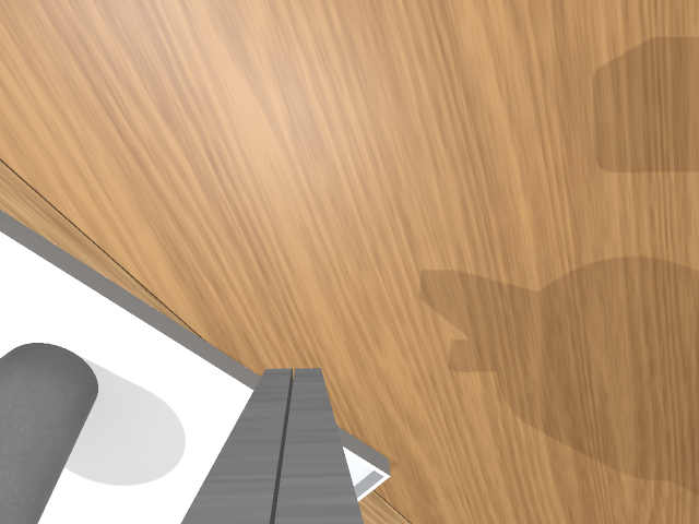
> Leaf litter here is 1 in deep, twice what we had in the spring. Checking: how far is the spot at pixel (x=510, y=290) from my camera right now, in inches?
9 in
